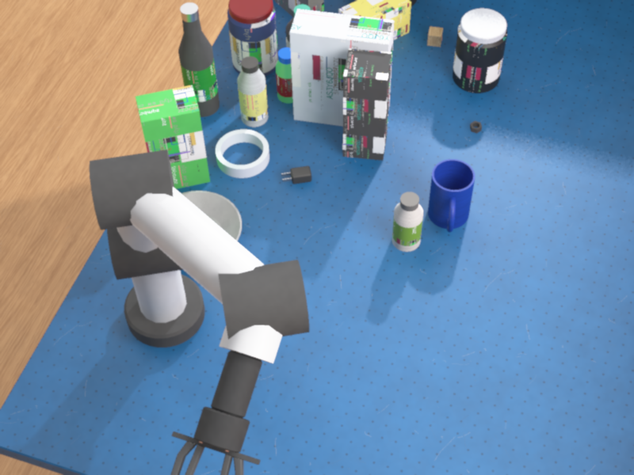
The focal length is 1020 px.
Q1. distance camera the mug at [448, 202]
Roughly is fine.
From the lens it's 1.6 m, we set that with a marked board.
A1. It's 1.6 m, as stated.

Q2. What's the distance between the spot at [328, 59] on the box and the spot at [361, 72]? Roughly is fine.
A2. It comes to 0.1 m.

